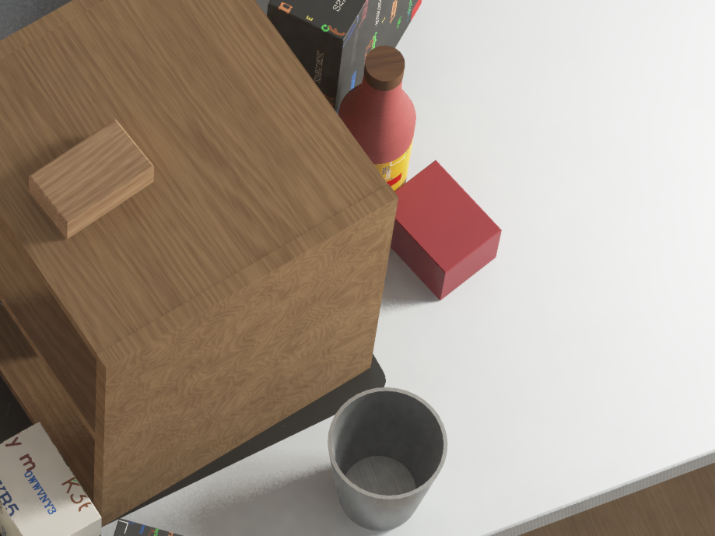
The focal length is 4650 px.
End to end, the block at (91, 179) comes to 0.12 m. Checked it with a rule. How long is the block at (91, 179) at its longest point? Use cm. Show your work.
Real span ≈ 12.0 cm (your figure)
Answer: 12.0 cm
